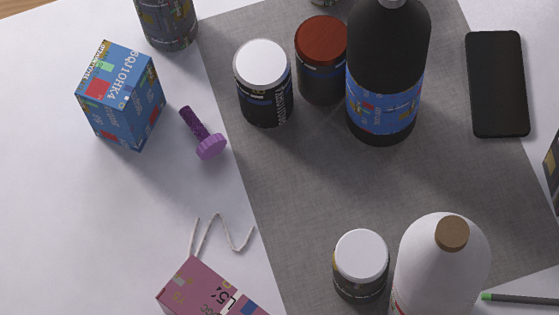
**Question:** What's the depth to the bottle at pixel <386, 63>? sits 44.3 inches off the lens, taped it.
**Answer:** 44.3 inches

